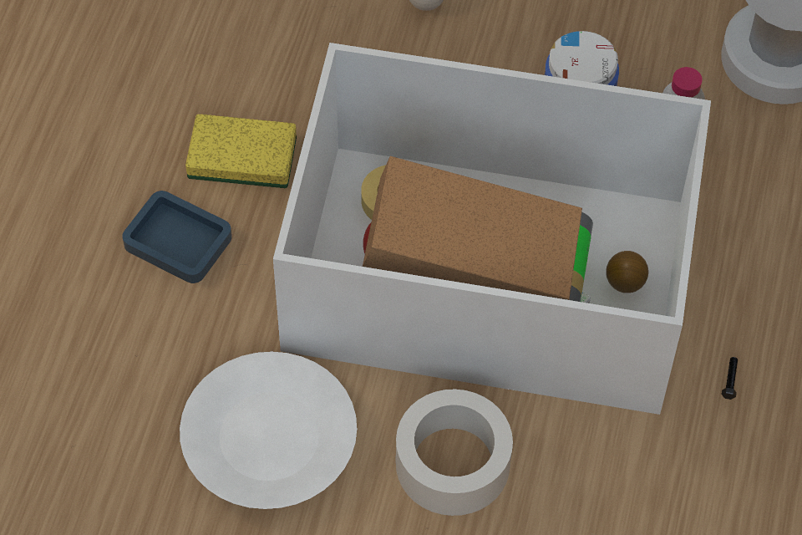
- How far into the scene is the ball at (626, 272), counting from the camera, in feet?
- 6.5 feet.
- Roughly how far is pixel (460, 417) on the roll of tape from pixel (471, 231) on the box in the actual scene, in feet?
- 0.6 feet.
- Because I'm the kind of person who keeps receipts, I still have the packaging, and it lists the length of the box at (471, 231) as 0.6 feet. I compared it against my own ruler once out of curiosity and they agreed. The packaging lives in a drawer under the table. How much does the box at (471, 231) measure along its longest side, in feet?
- 0.6 feet.
